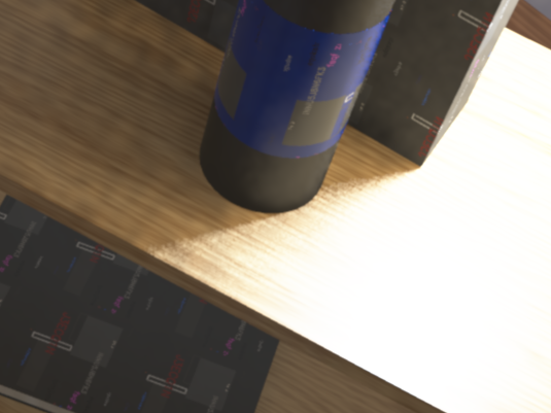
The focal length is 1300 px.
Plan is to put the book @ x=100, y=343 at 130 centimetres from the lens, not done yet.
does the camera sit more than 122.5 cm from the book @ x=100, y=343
no
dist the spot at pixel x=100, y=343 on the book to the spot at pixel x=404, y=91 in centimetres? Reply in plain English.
approx 34.7 cm
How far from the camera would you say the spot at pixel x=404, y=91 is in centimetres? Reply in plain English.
The camera is 60.7 cm from the spot at pixel x=404, y=91.
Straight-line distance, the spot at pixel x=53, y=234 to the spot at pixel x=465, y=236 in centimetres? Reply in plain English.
Just about 38.9 cm.
